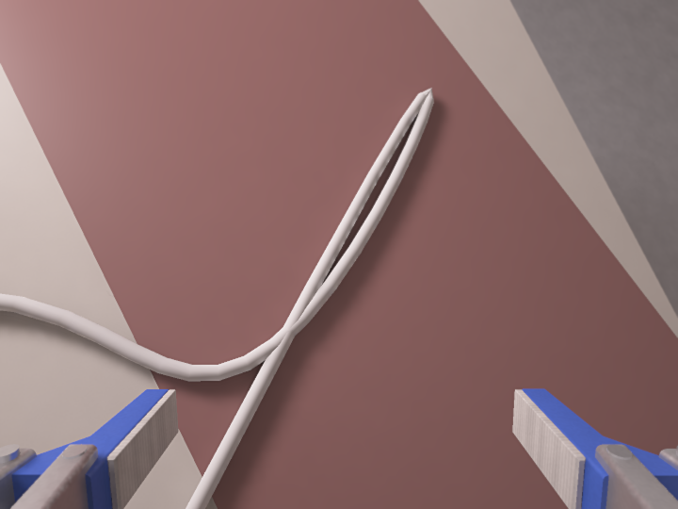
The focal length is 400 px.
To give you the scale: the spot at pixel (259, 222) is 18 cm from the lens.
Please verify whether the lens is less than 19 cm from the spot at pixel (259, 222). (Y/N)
Y
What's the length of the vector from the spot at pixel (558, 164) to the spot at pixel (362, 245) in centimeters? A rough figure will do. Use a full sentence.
In the real scene, the spot at pixel (558, 164) and the spot at pixel (362, 245) are separated by 14 cm, point to point.
